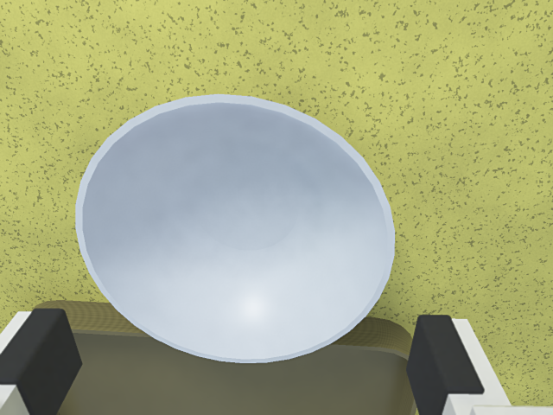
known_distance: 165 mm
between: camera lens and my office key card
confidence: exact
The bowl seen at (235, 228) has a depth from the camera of 230 mm.
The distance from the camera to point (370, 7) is 177 mm.
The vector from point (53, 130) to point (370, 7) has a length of 163 mm.
